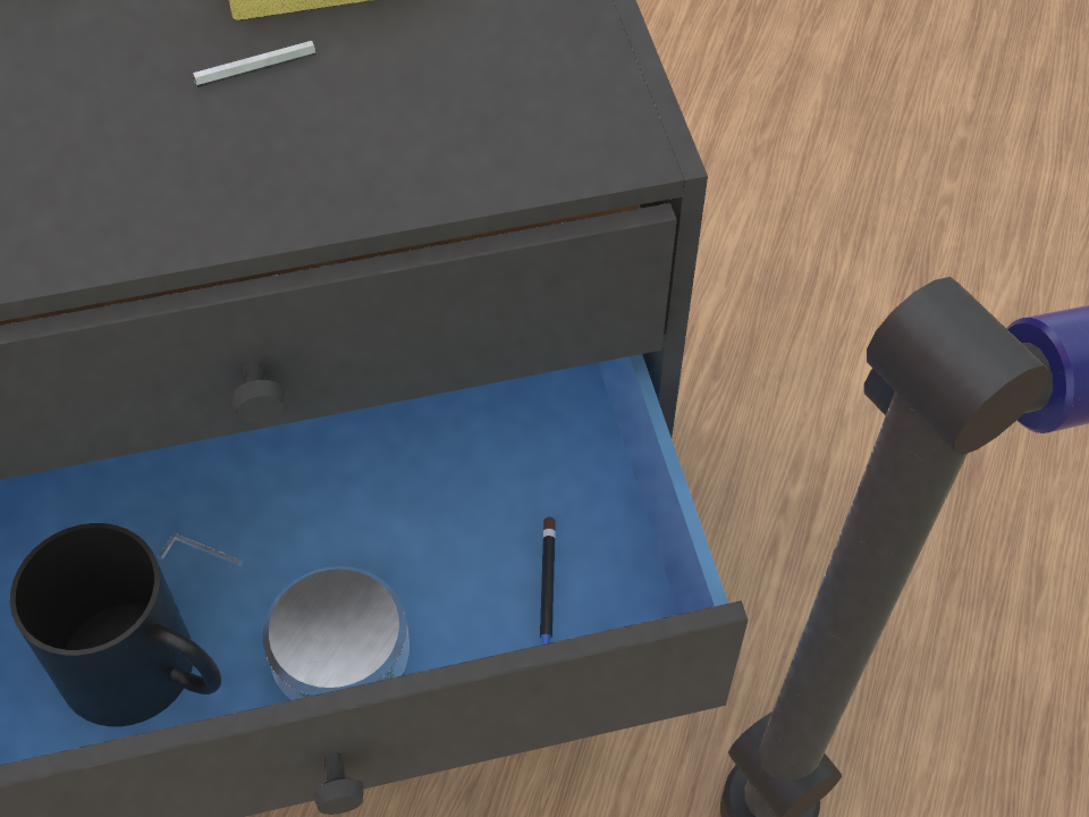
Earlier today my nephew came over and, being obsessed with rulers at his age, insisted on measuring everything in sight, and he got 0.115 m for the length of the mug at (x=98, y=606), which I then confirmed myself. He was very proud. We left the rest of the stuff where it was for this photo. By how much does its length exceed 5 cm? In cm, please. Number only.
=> 6.5
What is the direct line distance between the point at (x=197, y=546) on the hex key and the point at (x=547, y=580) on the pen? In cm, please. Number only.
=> 20.6
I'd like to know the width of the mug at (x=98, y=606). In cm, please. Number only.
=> 7.2
